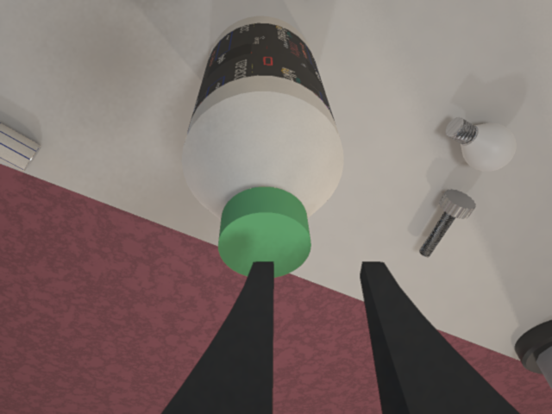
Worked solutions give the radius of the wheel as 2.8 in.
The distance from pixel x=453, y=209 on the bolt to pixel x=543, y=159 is 3 in.
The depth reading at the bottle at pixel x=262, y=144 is 5.3 in.
